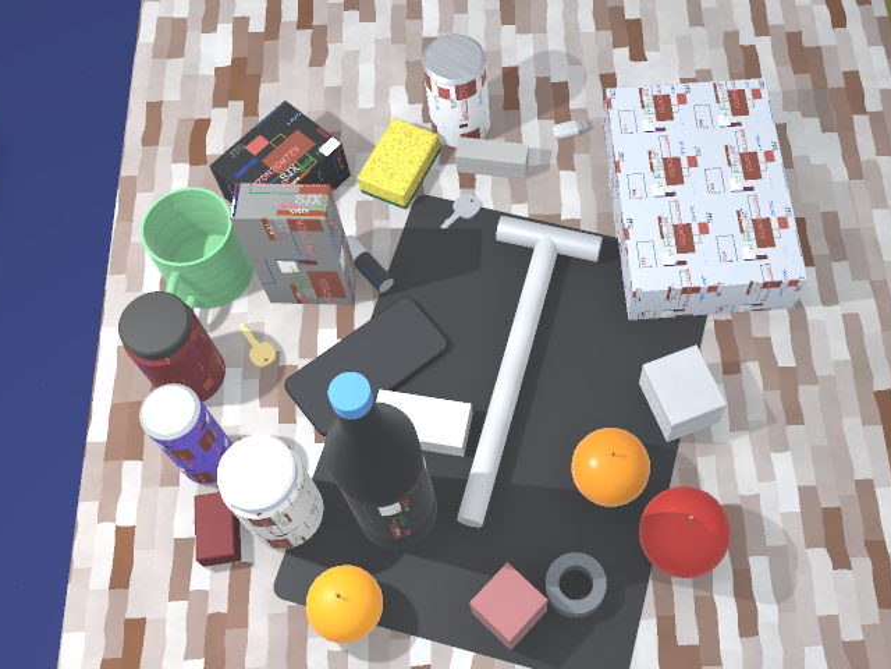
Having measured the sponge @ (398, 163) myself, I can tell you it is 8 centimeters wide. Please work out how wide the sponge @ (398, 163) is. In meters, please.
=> 0.08 m
